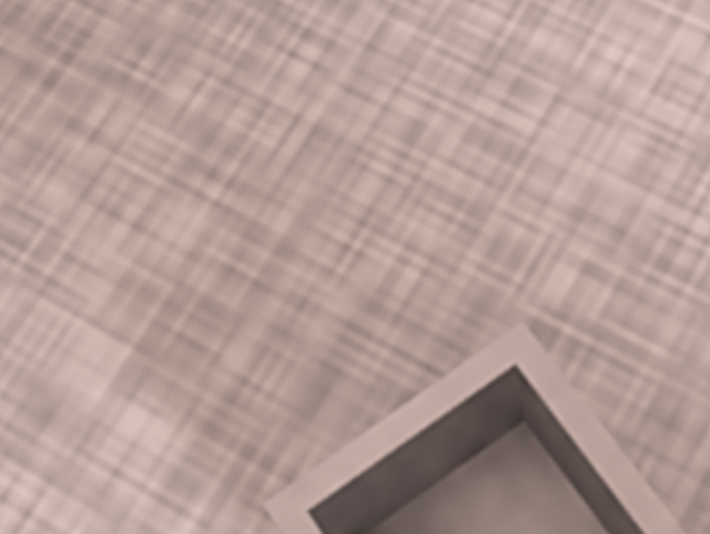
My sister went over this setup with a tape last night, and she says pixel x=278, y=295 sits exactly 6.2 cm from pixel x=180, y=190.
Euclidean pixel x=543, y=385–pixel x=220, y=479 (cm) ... 14.5
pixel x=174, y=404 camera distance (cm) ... 40.3
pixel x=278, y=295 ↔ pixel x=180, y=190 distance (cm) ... 6.2
